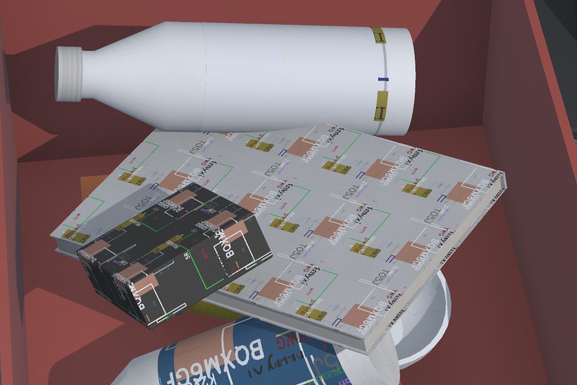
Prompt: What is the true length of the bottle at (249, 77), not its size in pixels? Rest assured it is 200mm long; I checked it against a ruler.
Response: The span of the bottle at (249, 77) along its longest direction is 200mm.

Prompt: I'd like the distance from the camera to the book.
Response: The book sits 1269mm from the camera.

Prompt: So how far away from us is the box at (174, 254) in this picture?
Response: The distance between the lens and the box at (174, 254) is 1189mm.

